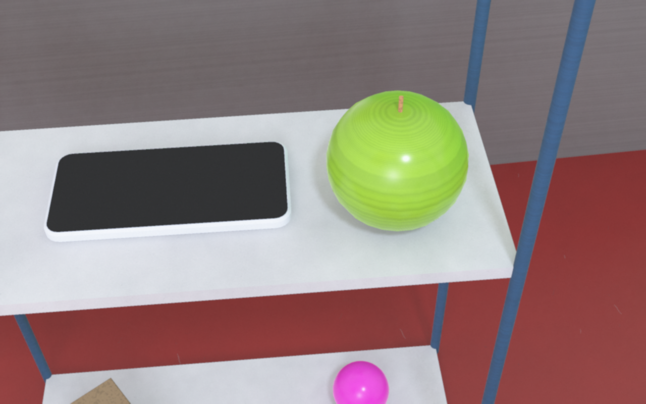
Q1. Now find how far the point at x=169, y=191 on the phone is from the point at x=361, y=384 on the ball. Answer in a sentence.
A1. They're about 11.5 inches apart.

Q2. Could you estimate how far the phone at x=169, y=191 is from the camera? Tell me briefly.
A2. Maybe 21.3 inches.

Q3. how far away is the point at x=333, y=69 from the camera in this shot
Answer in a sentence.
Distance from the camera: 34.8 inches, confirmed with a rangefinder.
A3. The camera is 34.8 inches from the point at x=333, y=69.

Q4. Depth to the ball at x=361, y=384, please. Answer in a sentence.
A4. The depth is 29.4 inches.

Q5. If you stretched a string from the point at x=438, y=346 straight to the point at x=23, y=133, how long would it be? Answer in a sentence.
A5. It comes to 17.1 inches.

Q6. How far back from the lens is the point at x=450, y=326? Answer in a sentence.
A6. It's 33.7 inches away.

